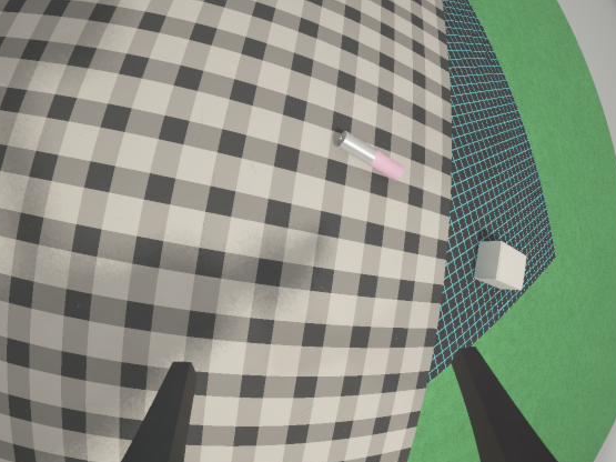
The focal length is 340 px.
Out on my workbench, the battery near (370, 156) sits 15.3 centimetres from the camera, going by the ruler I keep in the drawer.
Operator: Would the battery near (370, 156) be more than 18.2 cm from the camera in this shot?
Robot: no
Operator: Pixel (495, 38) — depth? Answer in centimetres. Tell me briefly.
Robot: It's 136.7 cm away.
